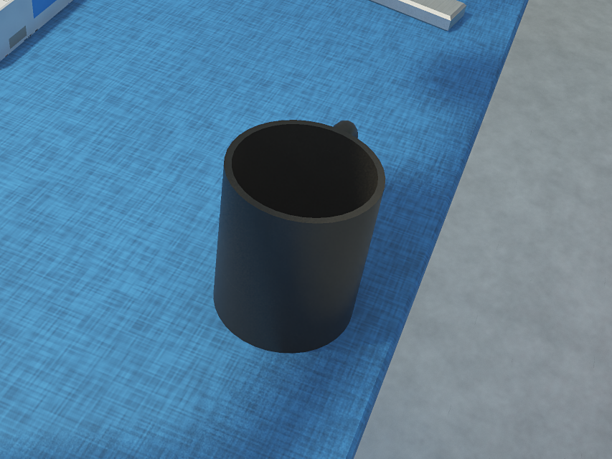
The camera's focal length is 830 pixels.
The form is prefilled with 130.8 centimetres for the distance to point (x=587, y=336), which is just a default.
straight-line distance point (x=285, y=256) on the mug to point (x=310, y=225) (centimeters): 1.9
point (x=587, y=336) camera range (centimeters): 124.2
